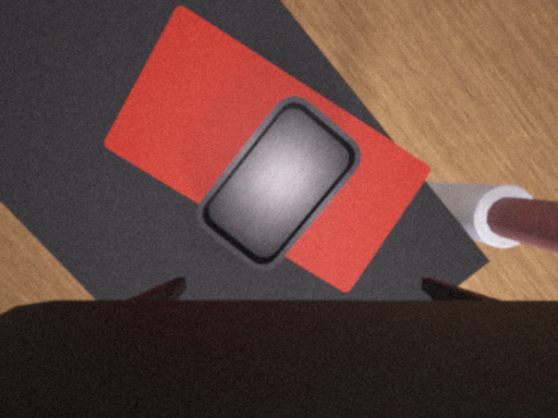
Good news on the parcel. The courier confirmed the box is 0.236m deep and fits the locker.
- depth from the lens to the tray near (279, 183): 0.428m.
